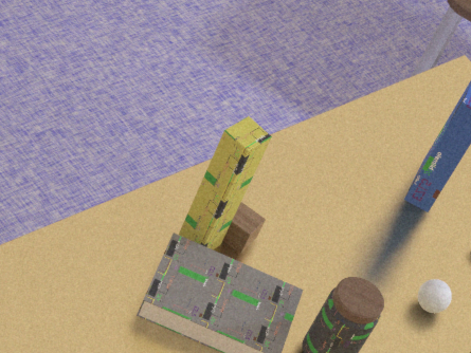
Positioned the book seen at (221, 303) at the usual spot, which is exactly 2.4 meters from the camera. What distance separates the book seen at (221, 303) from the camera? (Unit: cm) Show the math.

Distance from the camera: about 240.0 cm (your figure)
Answer: 240.0 cm
